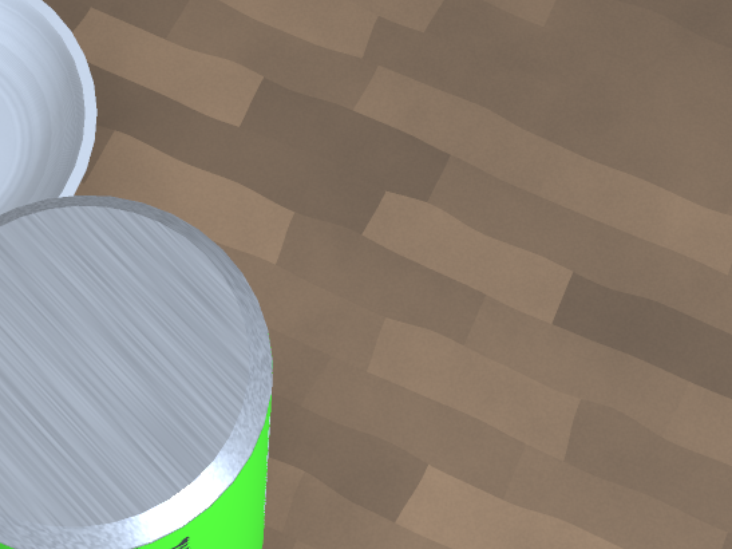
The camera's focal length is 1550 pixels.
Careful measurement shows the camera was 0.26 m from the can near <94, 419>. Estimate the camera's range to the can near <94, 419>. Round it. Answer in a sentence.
Along the camera's viewing axis, the can near <94, 419> is 0.26 m out.
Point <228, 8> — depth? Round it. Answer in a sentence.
In camera coordinates, point <228, 8> has a depth of 0.44 m.
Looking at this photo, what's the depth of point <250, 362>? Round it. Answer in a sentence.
The distance from the camera to point <250, 362> is 0.27 m.
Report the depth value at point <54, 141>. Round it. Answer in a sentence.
The z-distance from the camera to point <54, 141> is 0.41 m.
